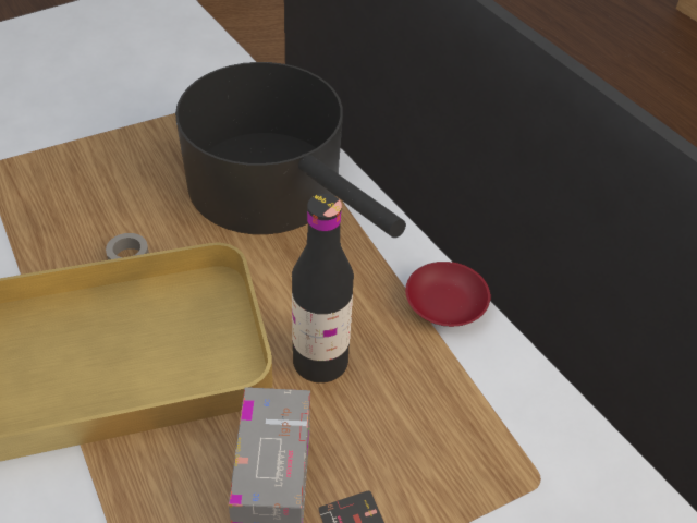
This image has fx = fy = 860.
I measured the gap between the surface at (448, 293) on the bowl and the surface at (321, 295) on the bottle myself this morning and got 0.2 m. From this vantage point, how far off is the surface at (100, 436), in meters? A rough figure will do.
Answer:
0.72
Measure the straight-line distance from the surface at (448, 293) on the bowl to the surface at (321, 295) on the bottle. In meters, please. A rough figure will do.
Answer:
0.2
